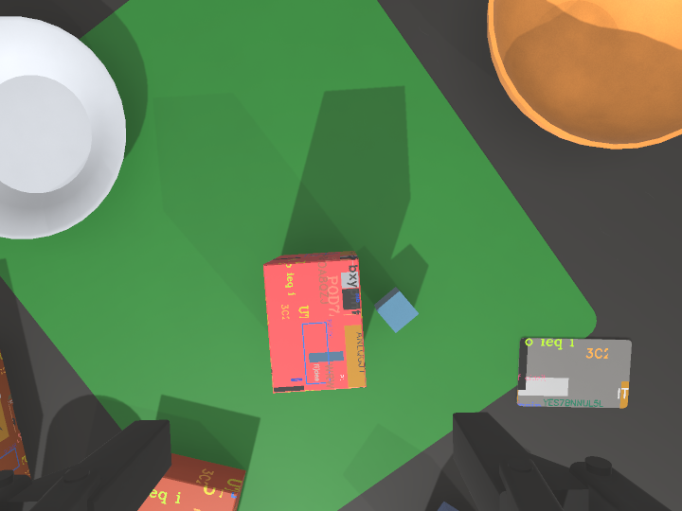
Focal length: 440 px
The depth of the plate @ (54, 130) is 32.3 cm.
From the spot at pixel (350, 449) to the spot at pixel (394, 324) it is 11.1 cm.
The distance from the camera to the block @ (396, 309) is 31.4 cm.
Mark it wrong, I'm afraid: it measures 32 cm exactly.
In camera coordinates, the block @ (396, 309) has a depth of 32 cm.
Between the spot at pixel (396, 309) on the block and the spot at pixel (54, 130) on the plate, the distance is 28.9 cm.
